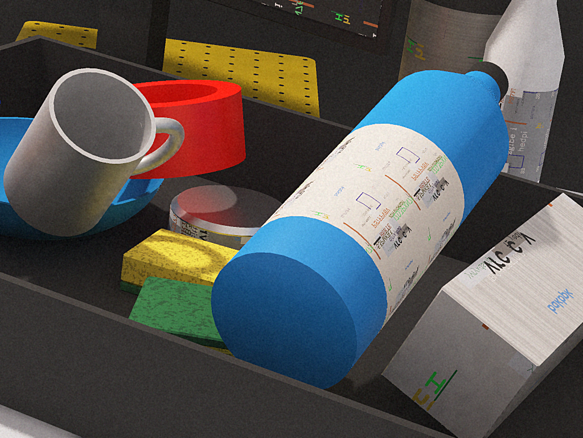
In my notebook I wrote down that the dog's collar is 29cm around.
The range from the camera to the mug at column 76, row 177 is 105cm.
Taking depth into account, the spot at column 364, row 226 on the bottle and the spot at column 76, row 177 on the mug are 21cm apart.
